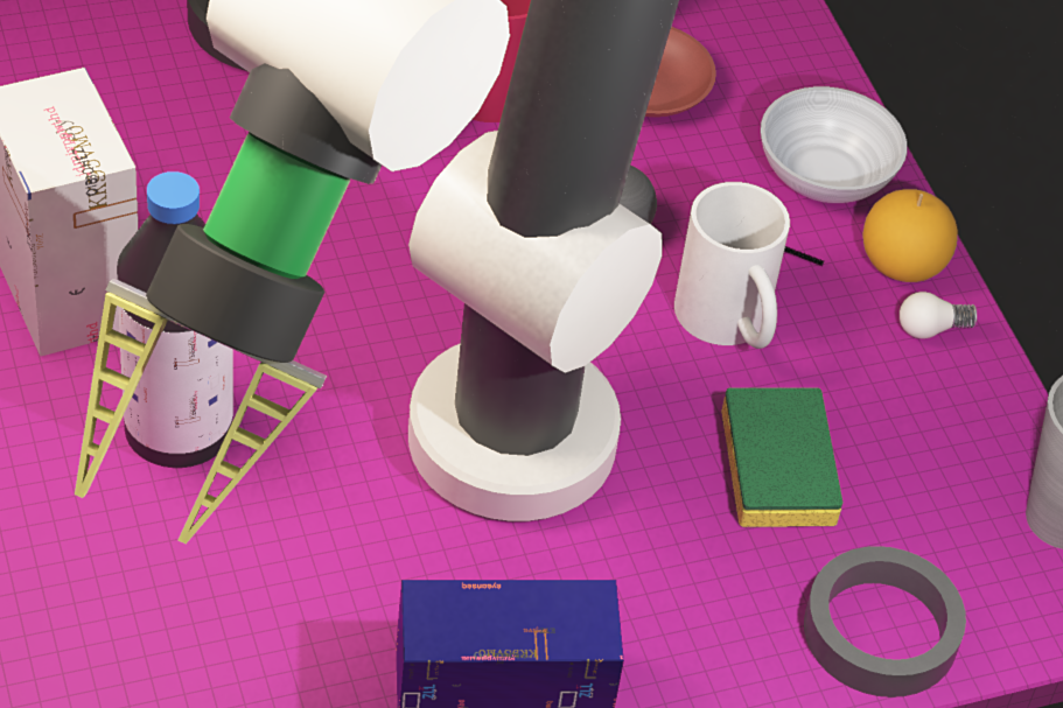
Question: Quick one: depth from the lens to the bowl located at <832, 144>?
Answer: 6.3 ft.

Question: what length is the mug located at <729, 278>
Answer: 0.4 ft.

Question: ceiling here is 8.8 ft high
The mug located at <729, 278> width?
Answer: 0.2 ft.

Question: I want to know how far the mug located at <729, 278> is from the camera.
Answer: 5.7 ft.

